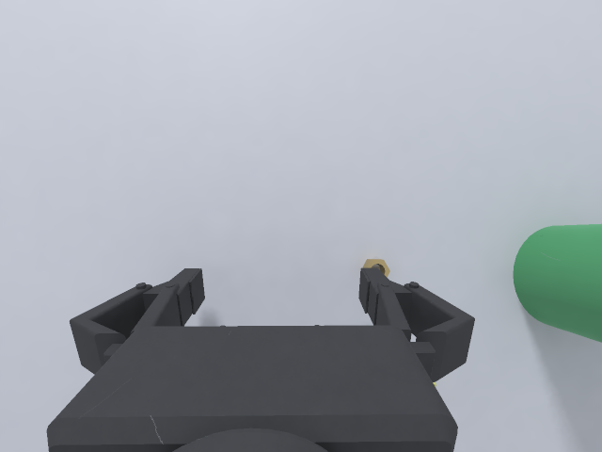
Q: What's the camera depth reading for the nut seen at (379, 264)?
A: about 7.3 in
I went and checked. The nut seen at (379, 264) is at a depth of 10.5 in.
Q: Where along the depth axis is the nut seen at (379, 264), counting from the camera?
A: 10.5 in
